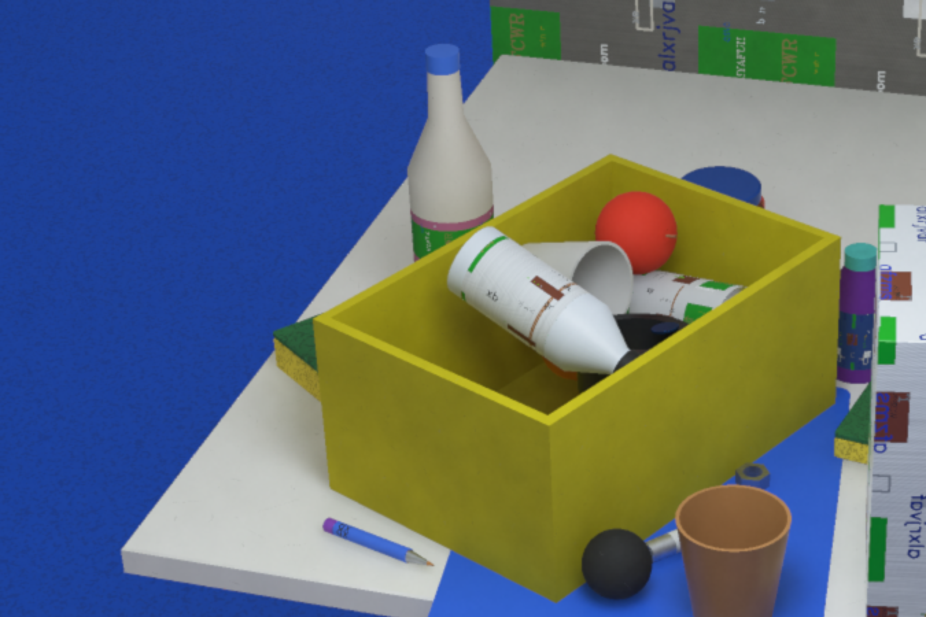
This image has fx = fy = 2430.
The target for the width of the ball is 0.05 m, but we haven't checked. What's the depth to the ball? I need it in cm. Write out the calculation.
Real span ≈ 5.4 cm
Endpoints: (582, 564), (650, 564)
Span in pixels = 650 - 582 = 68 px
Distance = focal length · real span / span in pixels = 2430 · 5.4 / 68 = 193.0 cm
